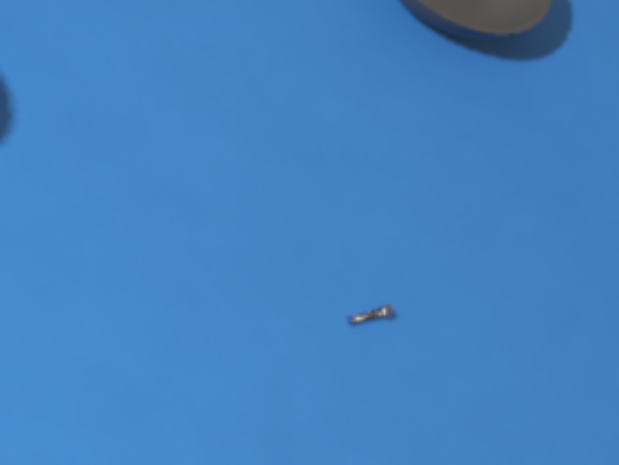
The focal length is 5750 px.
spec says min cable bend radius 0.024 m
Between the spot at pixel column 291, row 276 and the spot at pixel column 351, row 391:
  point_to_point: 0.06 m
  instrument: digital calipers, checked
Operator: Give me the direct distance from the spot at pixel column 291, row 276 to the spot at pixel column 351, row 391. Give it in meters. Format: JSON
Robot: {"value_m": 0.06}
